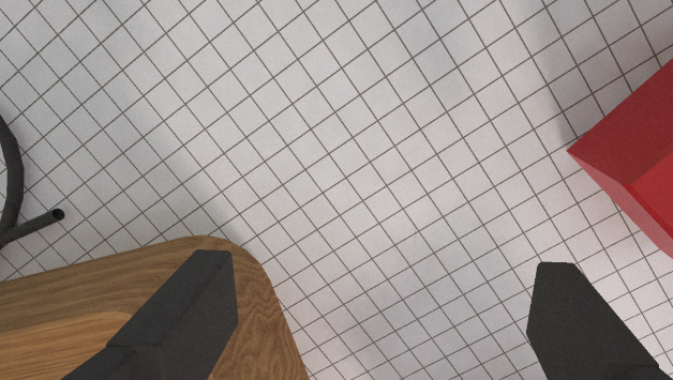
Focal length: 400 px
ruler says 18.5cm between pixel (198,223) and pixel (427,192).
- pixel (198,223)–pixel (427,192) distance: 18.5cm
